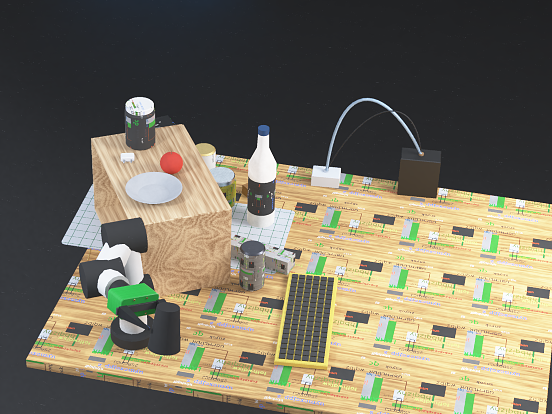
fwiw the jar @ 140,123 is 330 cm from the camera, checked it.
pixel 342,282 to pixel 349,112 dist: 187 cm
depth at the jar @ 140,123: 330 cm
